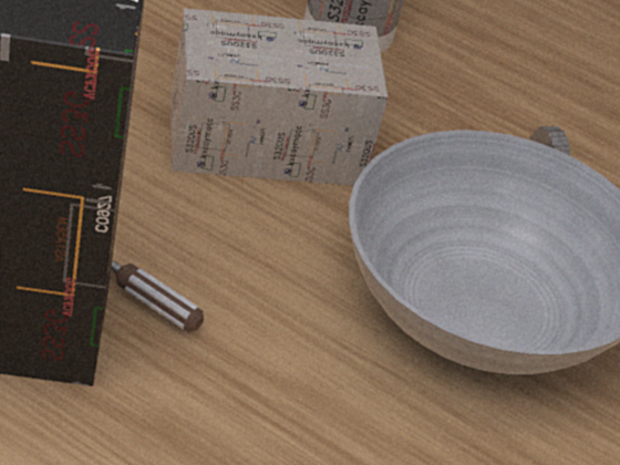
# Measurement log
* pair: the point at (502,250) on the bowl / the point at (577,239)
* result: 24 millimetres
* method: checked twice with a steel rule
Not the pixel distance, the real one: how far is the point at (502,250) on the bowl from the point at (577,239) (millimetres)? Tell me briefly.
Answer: 24 millimetres, as you mentioned.
